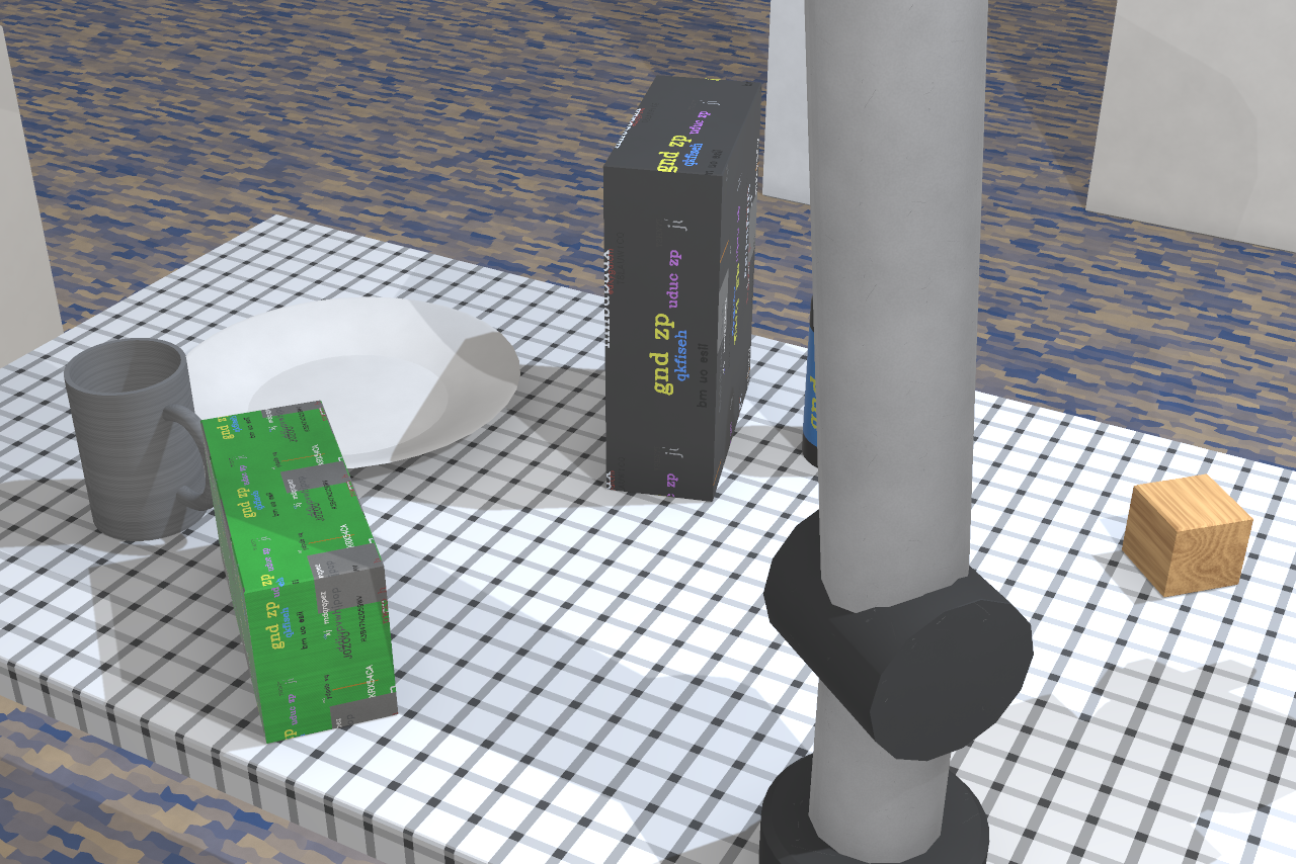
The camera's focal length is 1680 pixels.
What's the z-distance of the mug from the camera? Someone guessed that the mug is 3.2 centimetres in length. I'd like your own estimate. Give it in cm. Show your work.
True size ≈ 11.9 cm
Edge pixels: (120, 339), (160, 537)
Size in the image = √((160 - 120)² + (537 - 339)²) = 202 px
Depth = focal length · true size / size in the image = 1680 · 11.9 / 202 = 99.0 cm
